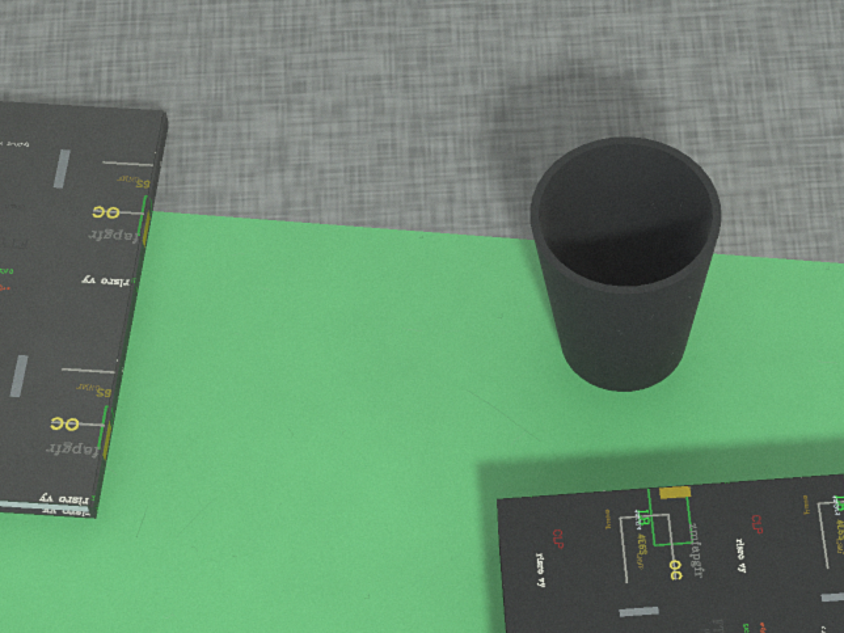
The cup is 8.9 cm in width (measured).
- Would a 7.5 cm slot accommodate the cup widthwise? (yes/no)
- no
